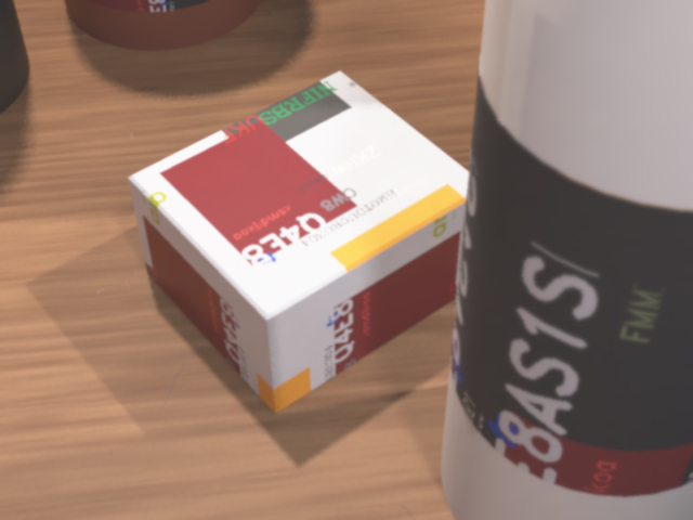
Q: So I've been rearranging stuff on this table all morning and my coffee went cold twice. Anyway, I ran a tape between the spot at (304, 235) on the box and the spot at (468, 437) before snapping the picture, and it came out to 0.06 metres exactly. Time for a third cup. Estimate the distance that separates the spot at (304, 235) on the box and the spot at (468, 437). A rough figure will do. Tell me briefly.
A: I get 0.06 metres.
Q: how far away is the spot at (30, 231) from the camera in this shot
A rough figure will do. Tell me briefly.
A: 0.3 metres.
